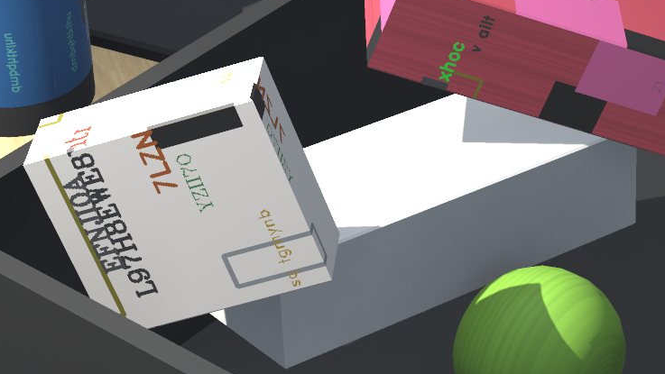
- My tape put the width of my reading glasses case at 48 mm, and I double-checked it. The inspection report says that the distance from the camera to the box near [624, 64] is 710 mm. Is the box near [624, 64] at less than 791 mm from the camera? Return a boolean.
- true
